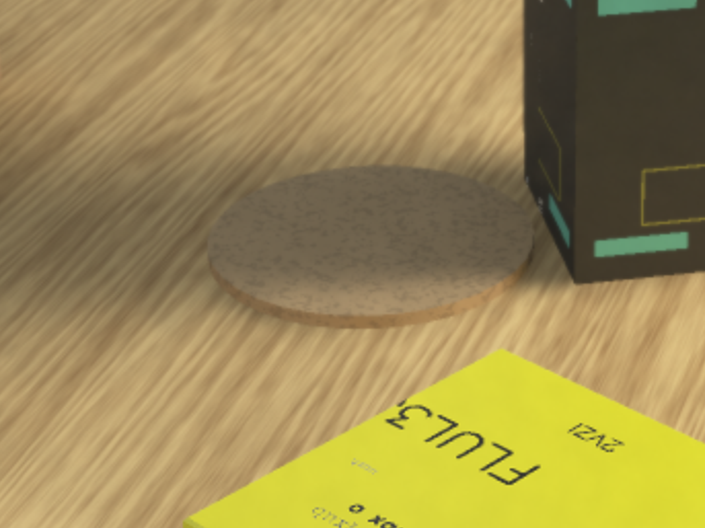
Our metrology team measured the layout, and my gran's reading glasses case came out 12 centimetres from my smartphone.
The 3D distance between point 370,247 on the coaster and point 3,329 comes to 10 centimetres.
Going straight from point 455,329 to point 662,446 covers 13 centimetres.
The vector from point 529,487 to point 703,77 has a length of 17 centimetres.
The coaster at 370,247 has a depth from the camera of 61 centimetres.
